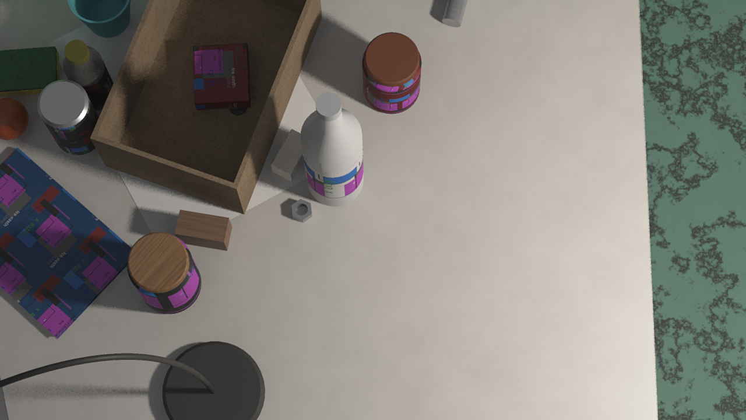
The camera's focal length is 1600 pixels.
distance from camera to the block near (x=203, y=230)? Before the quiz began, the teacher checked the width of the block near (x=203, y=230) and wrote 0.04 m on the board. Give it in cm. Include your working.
Real span = 4.0 cm, as given
Edge pixels: (200, 246), (206, 214)
Apparent span = sqrt((206 - 200)**2 + (246 - 214)**2) = 33 px
Distance = focal length * real span / apparent span = 1600 * 4.0 / 33 = 193.9 cm
